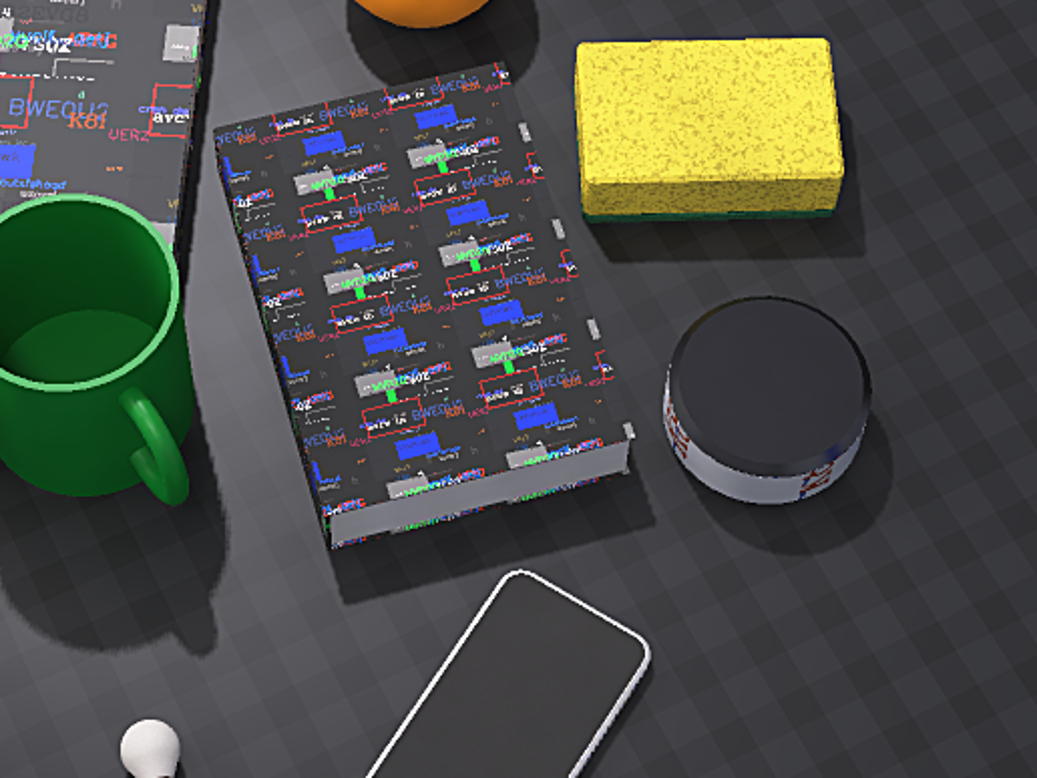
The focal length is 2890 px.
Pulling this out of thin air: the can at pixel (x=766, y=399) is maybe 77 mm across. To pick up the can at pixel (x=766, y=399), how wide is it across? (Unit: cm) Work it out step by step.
Depth ≈ 119.7 cm
Opposite edges: (670, 371), (862, 429)
Size in pixels = √((862 - 670)² + (429 - 371)²) = 201 px
Actual size = depth × size in pixels / focal length = 119.7 × 201 / 2890 = 8.3 cm
